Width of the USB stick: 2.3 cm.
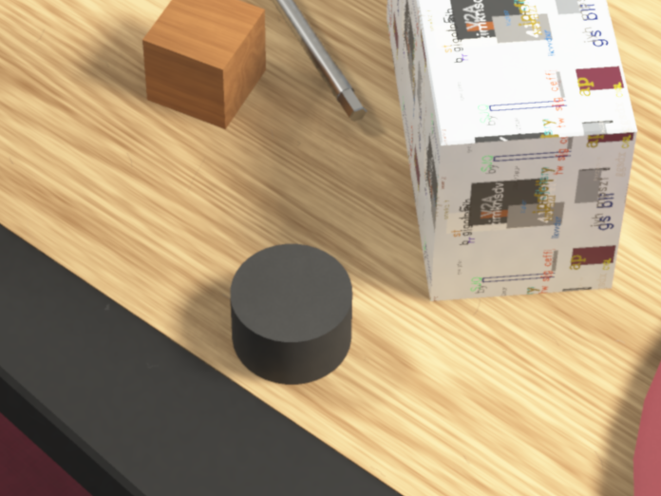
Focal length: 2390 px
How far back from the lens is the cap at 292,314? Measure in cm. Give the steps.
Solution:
Physical size ~ 3.8 cm
Endpoints: (231, 314), (351, 314)
Size in the image = 351 - 231 = 120 px
Distance = focal length * physical size / size in the image = 2390 * 3.8 / 120 = 75.7 cm
